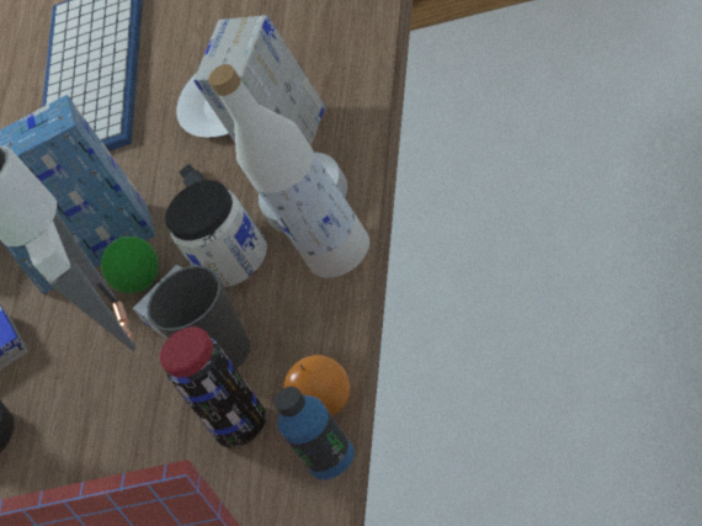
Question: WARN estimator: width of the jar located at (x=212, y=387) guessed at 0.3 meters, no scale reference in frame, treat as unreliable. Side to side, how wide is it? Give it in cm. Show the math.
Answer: Depth: about 301.7 cm
Edges: (188, 405), (236, 369)
Size in pixels = sqrt((236 - 188)^2 + (405 - 369)^2) = 60 px
Focal length: about 2840 px
True size = depth * size in pixels / focal length = 301.7 * 60 / 2840 = 6.4 cm
